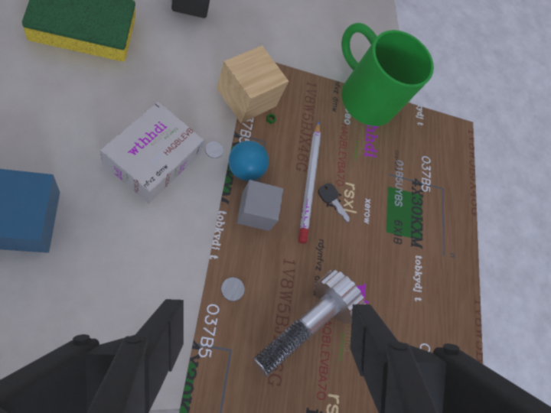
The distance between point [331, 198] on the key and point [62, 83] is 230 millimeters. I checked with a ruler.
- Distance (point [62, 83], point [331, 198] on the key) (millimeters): 230
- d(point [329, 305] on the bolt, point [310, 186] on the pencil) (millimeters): 100
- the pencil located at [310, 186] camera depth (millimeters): 376
